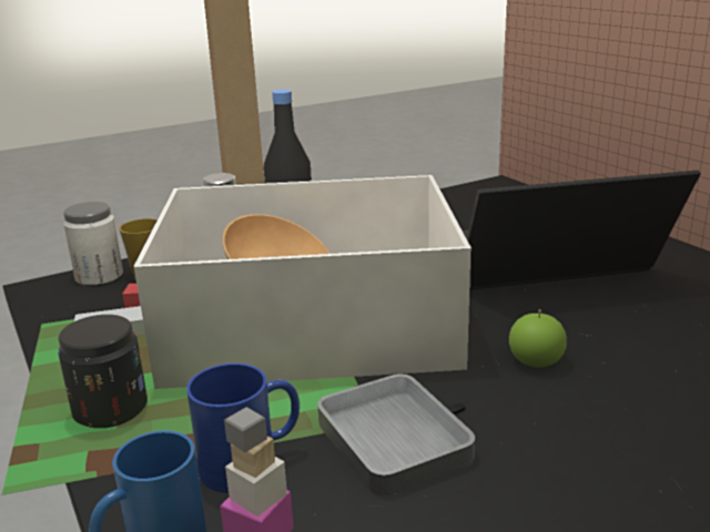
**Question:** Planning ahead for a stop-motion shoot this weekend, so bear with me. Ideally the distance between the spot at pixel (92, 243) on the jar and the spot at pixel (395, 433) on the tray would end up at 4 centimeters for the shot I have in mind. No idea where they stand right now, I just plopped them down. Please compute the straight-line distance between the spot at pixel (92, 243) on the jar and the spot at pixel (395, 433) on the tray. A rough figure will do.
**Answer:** approx 64 centimeters

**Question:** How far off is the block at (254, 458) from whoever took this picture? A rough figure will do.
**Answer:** Depth: 61 centimeters.

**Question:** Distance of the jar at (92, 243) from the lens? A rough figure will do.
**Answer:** I'd say 121 centimeters.

